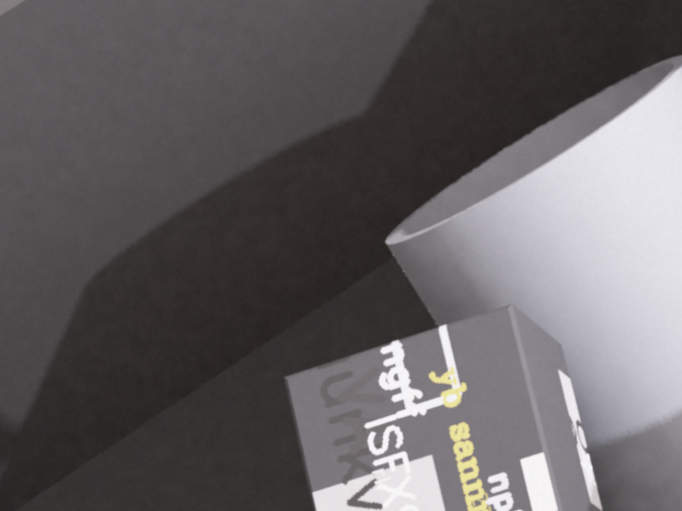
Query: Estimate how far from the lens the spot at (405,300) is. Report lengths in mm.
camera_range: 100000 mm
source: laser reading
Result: Roughly 1046 mm. The 100000 mm figure must have the wrong number or unit.
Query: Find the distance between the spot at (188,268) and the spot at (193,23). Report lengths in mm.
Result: 105 mm
